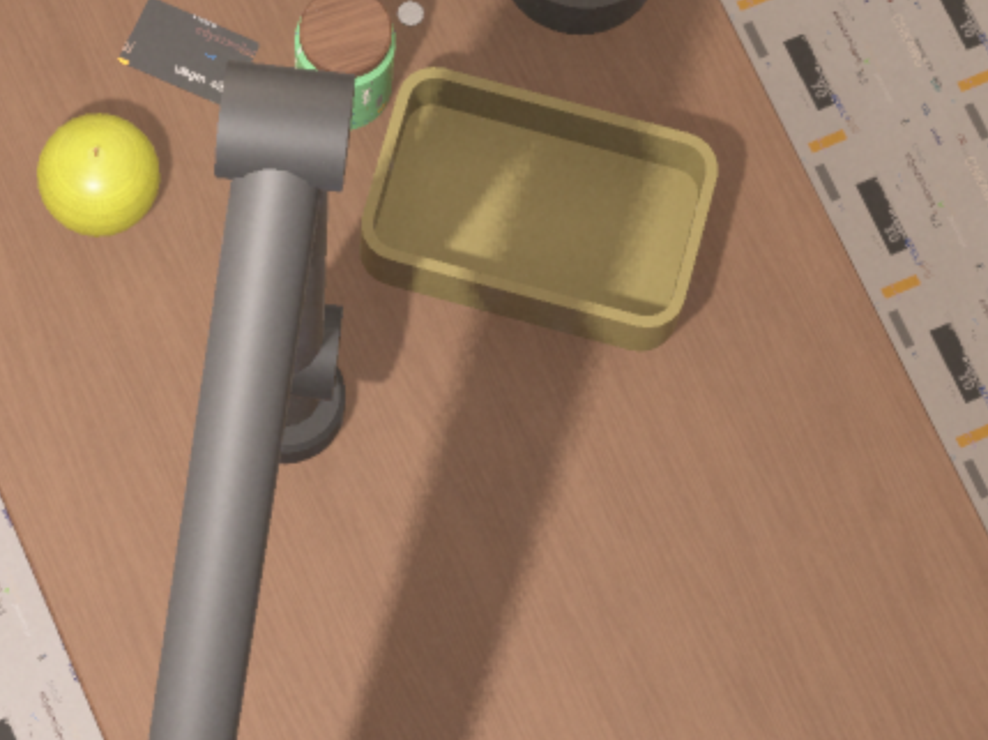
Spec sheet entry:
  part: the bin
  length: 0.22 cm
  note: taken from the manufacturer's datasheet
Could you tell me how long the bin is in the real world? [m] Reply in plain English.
0.22 cm can't be right. It looks like about 0.22 metres.

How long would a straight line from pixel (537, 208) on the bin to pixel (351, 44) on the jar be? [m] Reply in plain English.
That's roughly 0.18 metres.

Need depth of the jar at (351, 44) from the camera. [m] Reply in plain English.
About 2.5 metres.

